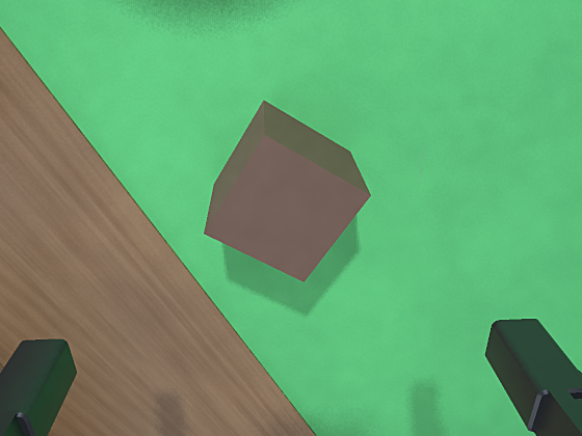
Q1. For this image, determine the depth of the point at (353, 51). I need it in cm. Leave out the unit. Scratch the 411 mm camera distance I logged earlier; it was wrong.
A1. 15

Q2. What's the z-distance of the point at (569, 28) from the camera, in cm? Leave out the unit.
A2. 15.1

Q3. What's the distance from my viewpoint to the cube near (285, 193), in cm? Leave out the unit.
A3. 13.3

